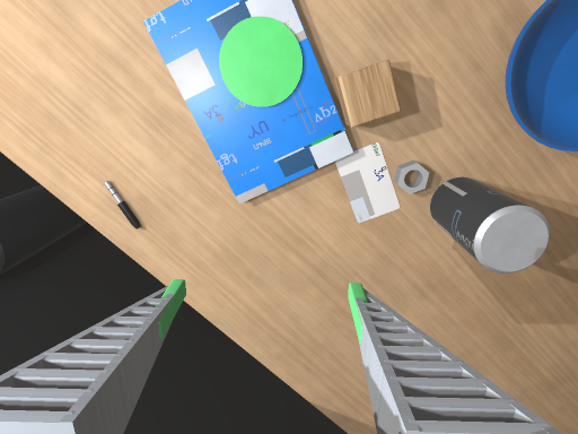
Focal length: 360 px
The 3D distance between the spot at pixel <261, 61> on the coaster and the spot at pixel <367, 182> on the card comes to 17.9 centimeters.
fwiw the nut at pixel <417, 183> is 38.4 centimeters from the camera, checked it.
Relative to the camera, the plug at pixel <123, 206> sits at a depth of 40 centimeters.
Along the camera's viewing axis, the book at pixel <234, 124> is 36.3 centimeters out.
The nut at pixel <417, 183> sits 38.4 centimeters from the camera.
